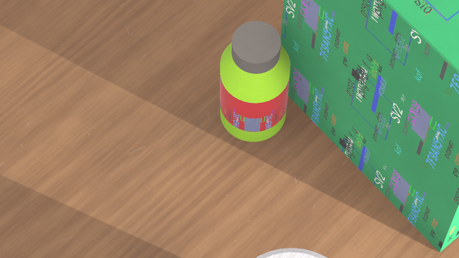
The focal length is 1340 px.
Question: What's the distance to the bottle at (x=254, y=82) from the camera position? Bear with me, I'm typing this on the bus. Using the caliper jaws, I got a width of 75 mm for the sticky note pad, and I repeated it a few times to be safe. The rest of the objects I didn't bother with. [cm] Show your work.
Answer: Physical size ≈ 4.3 cm
Edge pixels: (220, 81), (288, 81)
Apparent size = 288 - 220 = 68 px
Depth = focal length × physical size / apparent size = 1340 × 4.3 / 68 = 84.7 cm
